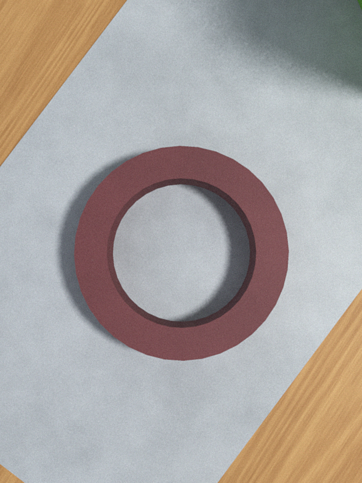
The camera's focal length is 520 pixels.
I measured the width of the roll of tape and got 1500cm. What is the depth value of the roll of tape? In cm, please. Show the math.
1500cm can't be right, so I'll go by the picture.
Real size ~ 10.9 cm
Opposite edges: (85, 301), (276, 205)
Size in pixels = sqrt((276 - 85)**2 + (301 - 205)**2) = 214 px
Depth = focal length * real size / size in pixels = 520 * 10.9 / 214 = 26.5 cm
